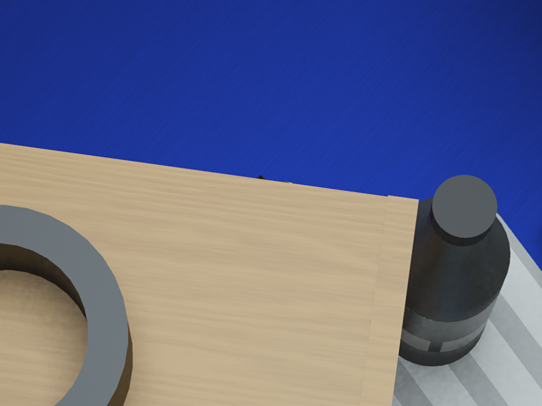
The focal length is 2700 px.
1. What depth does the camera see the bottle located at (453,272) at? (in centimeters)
Maybe 129.7 centimeters.
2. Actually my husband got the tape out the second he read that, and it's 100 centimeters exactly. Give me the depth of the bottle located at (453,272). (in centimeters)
100 centimeters, going by the figure you gave.
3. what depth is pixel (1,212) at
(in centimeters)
The depth is 84.3 centimeters.
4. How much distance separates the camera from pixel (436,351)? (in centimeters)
109.5 centimeters.
